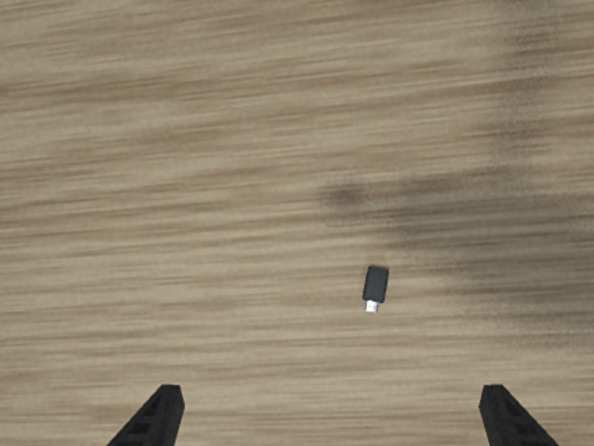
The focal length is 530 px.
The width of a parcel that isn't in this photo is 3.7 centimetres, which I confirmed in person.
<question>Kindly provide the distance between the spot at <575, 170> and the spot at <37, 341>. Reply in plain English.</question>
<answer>A string stretched from the spot at <575, 170> to the spot at <37, 341> would measure 39 centimetres.</answer>
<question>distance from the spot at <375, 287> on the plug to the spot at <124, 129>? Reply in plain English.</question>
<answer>The direct distance between the spot at <375, 287> on the plug and the spot at <124, 129> works out to 20.4 centimetres.</answer>
